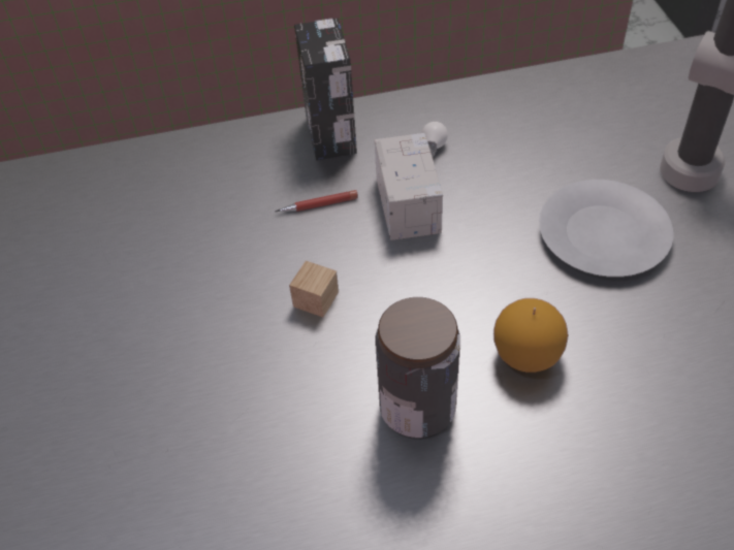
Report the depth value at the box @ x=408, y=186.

1.079 m

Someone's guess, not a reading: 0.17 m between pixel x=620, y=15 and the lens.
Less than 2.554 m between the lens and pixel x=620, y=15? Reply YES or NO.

YES

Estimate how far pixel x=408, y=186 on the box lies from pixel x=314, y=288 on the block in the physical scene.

0.181 m

